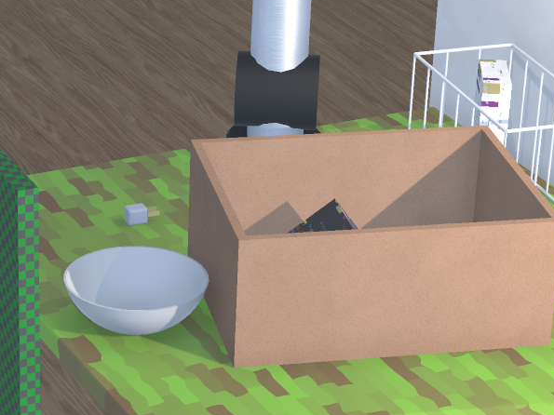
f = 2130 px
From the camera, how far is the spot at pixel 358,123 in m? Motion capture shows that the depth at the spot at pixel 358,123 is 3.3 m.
3.3 m.

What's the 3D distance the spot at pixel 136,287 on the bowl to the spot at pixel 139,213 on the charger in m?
0.22 m.

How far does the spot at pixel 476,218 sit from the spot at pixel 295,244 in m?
0.44 m.

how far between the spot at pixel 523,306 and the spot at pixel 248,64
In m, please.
0.65 m.

